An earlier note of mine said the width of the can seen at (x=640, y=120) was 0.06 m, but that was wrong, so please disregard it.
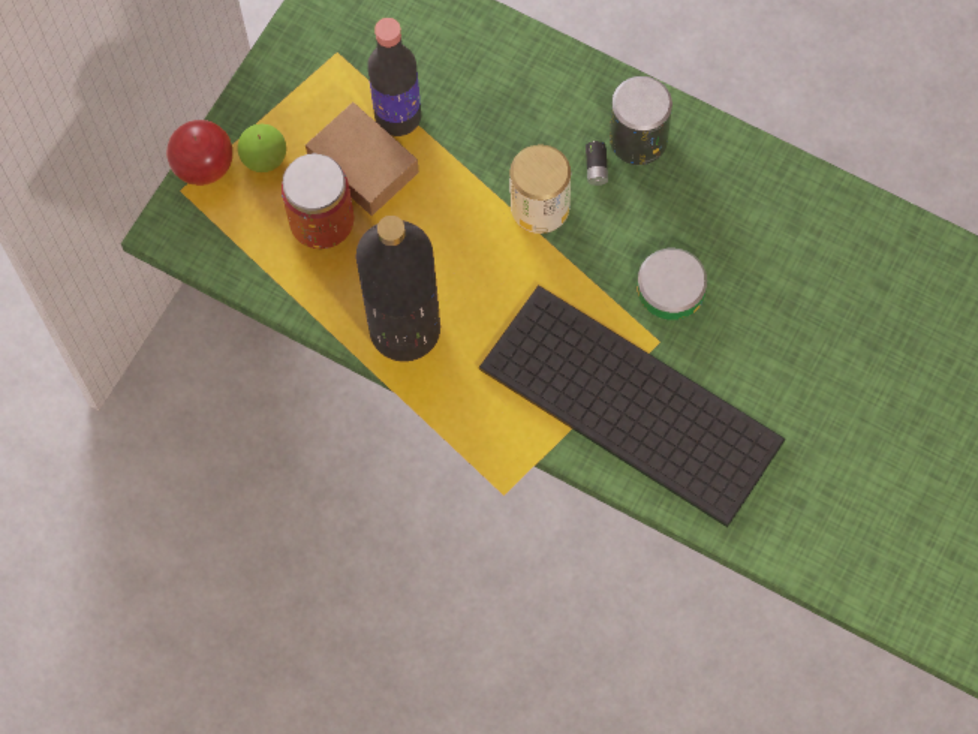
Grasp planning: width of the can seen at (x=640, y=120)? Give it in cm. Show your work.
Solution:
Distance from the camera ~ 284.3 cm
Edges: (612, 118), (670, 122)
Span in the image = sqrt((670 - 612)**2 + (122 - 118)**2) = 58 px
Focal length ~ 2320 px
Actual span = distance from the camera * span in the image / focal length = 284.3 * 58 / 2320 = 7.1 cm
